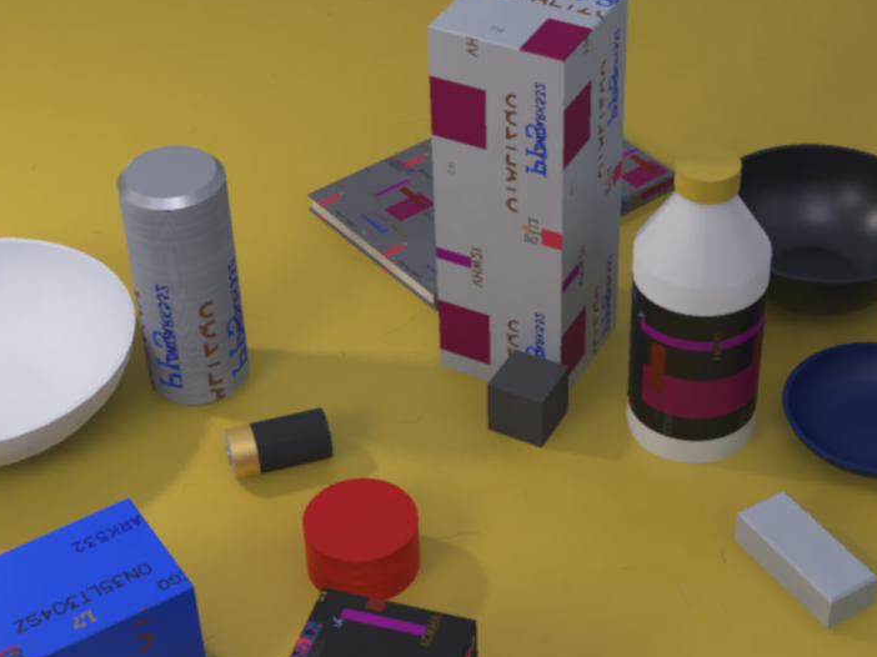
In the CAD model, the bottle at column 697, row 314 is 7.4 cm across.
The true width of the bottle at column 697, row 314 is 7.4 cm.
